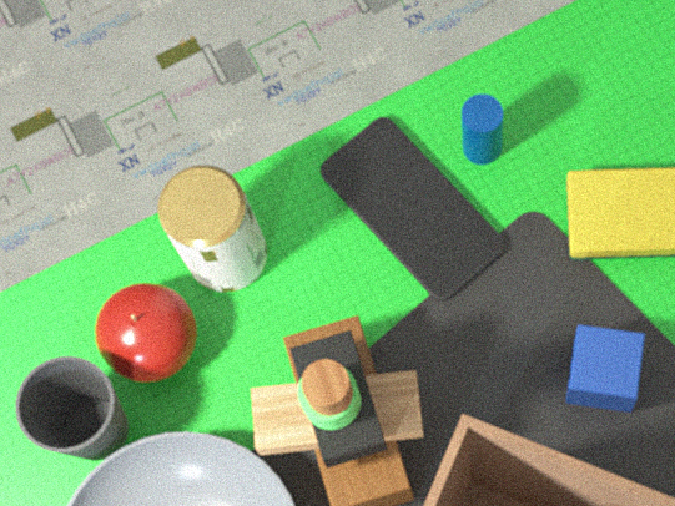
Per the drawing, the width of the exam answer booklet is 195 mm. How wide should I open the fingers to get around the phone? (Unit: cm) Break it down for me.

Depth ≈ 123.0 cm
Edges: (378, 239), (445, 177)
Span in the image = √((445 − 378)² + (239 − 177)²) = 91 px
Focal length ≈ 1490 px
True span = depth × span in the image / focal length = 123.0 × 91 / 1490 = 7.5 cm
